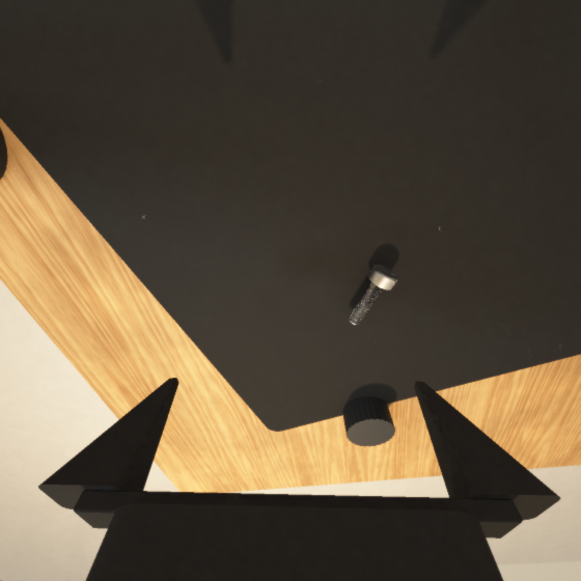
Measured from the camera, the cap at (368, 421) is 33 centimetres away.
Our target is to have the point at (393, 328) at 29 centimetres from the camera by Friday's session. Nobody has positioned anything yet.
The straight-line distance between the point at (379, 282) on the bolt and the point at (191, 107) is 18.6 centimetres.
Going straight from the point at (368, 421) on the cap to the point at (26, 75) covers 40.9 centimetres.
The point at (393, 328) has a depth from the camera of 29.3 centimetres.
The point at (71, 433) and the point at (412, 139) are 242.7 centimetres apart.
